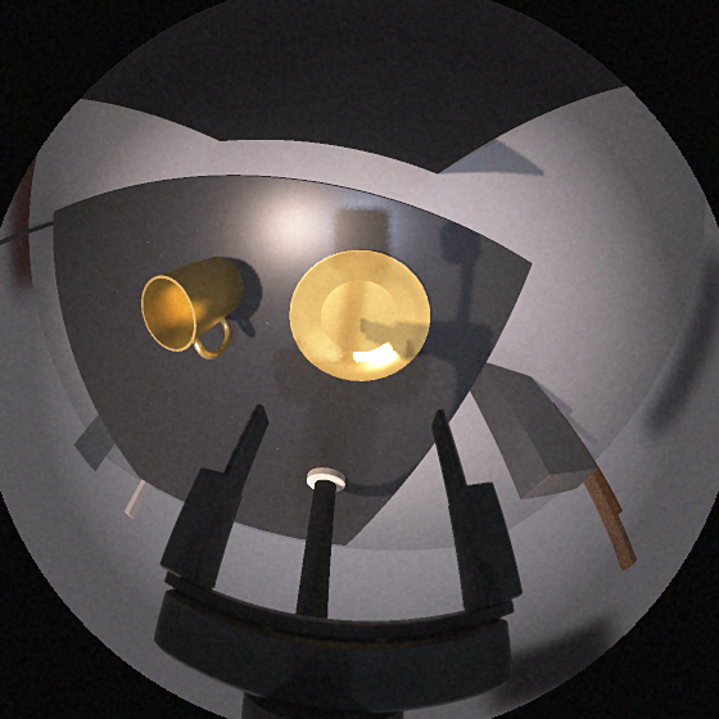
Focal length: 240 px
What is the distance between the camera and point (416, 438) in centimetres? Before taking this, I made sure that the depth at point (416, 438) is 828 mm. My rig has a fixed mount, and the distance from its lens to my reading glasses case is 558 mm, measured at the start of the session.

According to the information above, 82.8 cm.

